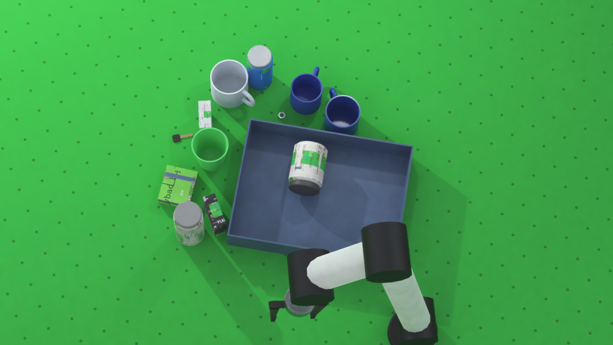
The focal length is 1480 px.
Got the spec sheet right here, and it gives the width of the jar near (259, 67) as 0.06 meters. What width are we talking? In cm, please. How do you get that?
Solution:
Actual size ≈ 6.0 cm, as given
There's nothing to calculate: the width is 6.0 cm.
